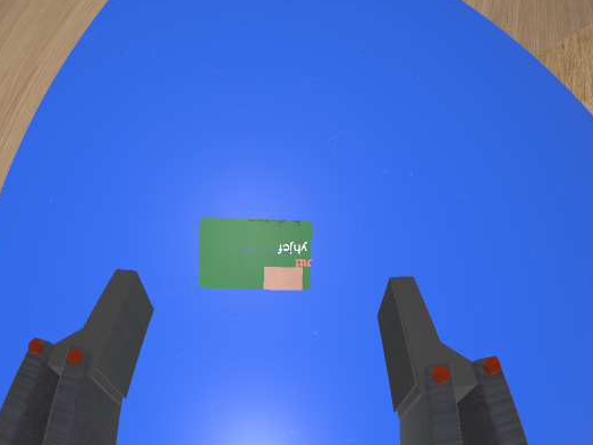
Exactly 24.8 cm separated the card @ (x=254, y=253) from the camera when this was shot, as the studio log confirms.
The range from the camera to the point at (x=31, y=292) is 21.8 cm.
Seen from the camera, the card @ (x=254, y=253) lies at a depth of 24.8 cm.
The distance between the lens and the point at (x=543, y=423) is 29.8 cm.
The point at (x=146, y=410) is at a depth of 23.1 cm.
